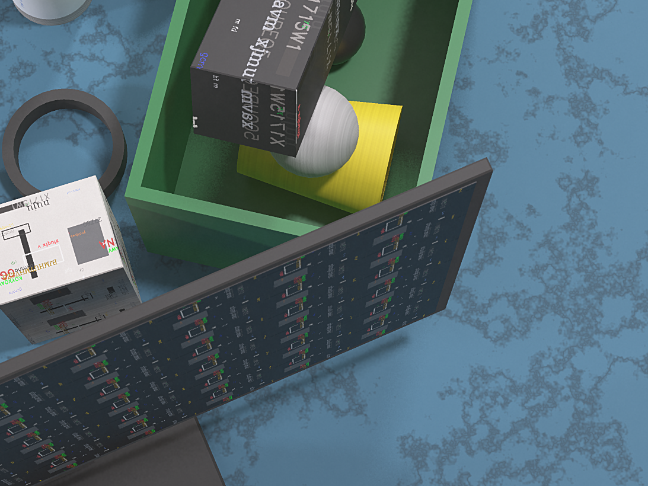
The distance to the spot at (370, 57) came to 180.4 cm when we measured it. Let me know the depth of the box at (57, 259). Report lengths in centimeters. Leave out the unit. 156.4
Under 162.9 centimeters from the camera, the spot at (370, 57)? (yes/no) no
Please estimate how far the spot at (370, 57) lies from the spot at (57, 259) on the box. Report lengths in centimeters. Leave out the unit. 41.3
